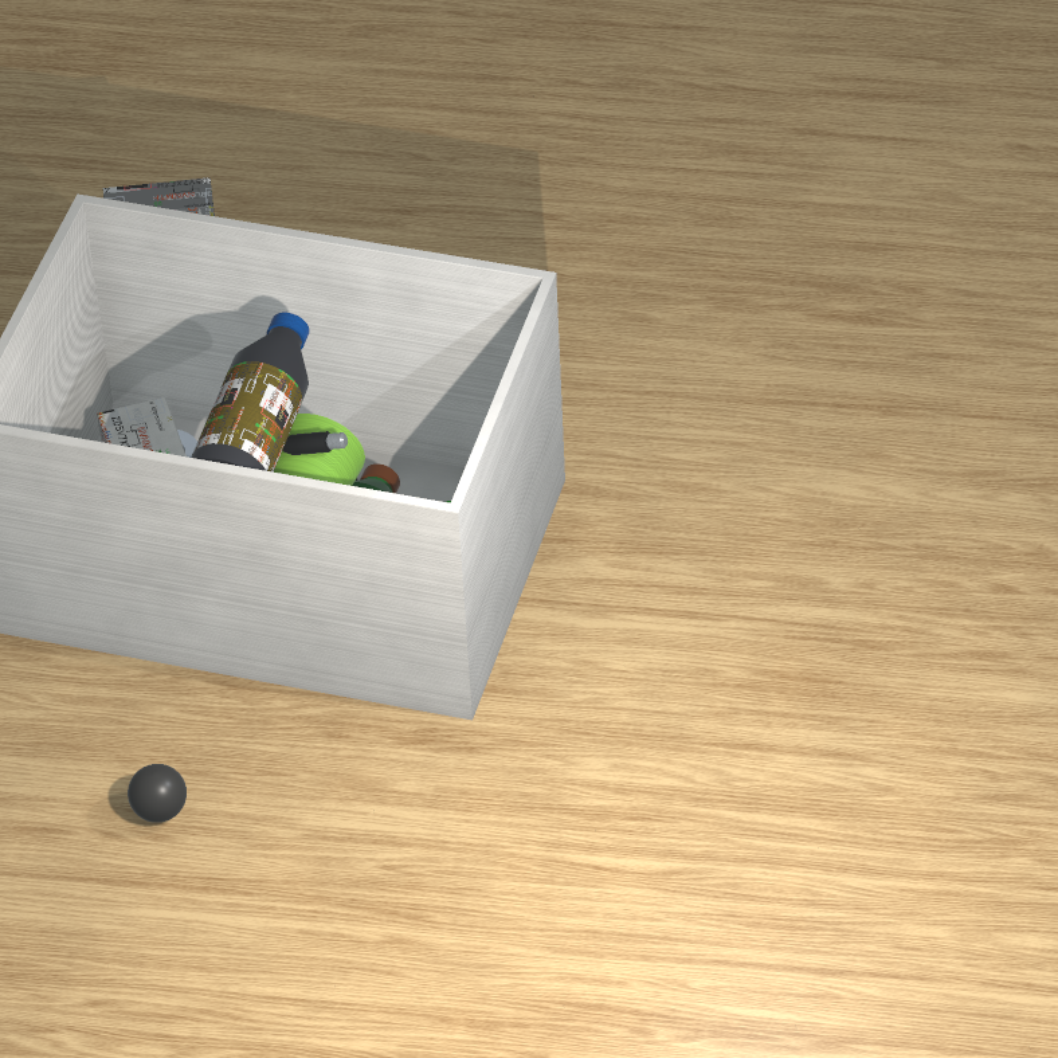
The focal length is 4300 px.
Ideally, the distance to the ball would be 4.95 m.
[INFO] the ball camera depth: 3.1 m
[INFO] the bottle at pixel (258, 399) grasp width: 0.06 m
